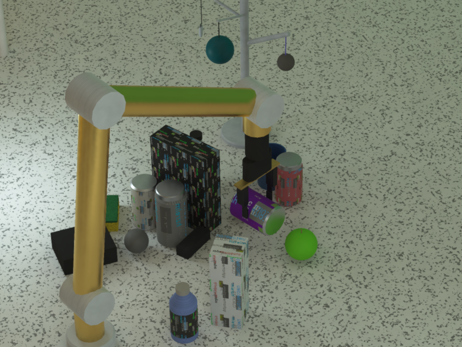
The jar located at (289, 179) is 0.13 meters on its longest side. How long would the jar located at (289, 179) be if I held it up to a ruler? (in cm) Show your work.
True size ≈ 13.0 cm (as stated)
Answer: 13.0 cm
